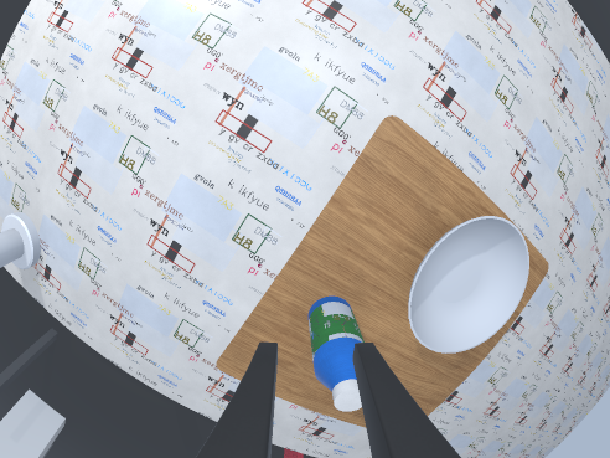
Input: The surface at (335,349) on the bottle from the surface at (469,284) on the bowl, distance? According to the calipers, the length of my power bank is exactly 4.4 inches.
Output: About 9.1 inches, straight-line.
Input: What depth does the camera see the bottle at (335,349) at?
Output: 10.2 inches from the camera.
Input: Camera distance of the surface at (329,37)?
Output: Close to 11.1 inches.
